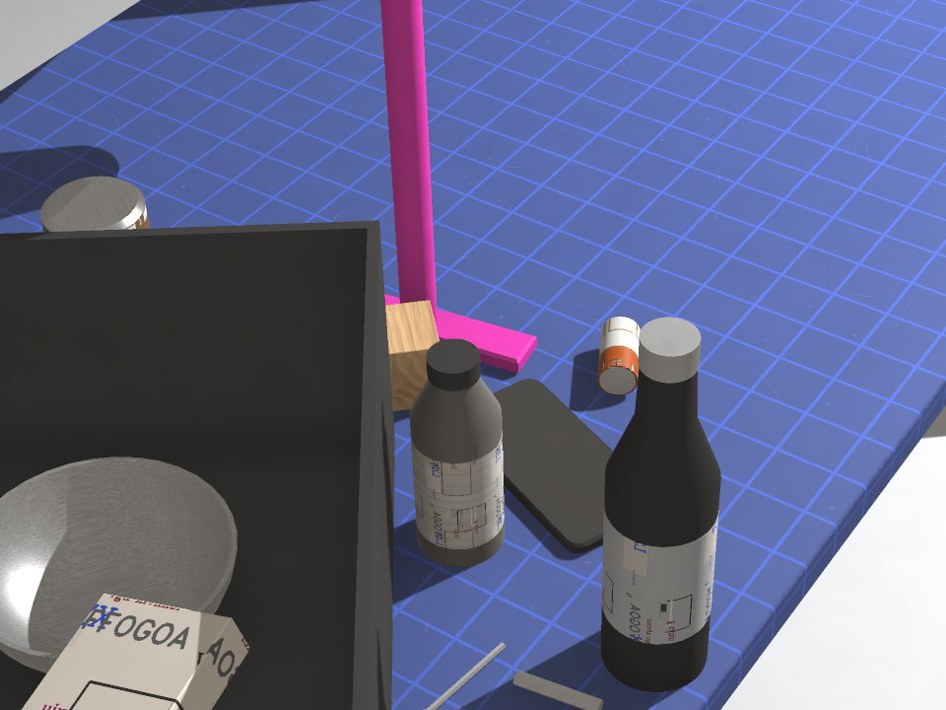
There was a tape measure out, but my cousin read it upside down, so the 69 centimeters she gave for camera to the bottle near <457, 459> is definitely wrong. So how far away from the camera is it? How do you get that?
Actual span ≈ 5.1 cm
Endpoints: (412, 455), (502, 450)
Span in pixels = sqrt((502 - 412)^2 + (455 - 450)^2) = 90 px
Focal length ≈ 1950 px
Depth = focal length * actual span / span in pixels = 1950 * 5.1 / 90 = 110.5 cm
